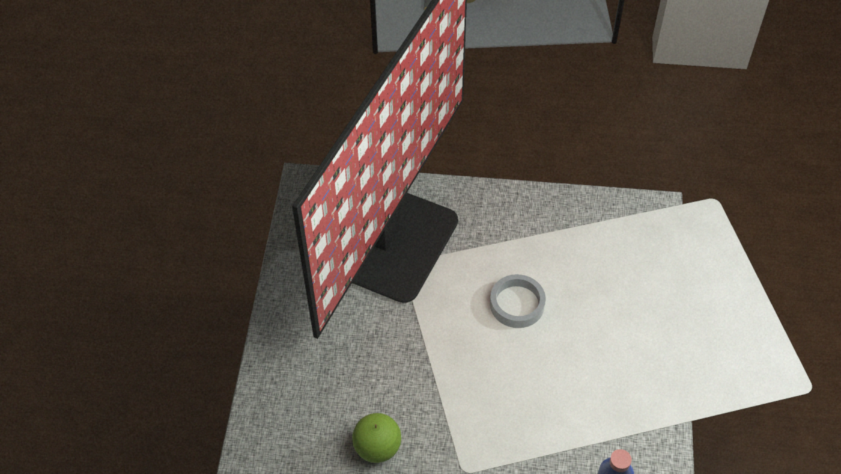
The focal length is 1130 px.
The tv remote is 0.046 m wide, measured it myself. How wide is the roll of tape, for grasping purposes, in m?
0.09 m

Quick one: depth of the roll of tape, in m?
1.99 m

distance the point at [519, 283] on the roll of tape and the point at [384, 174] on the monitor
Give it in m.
0.33 m

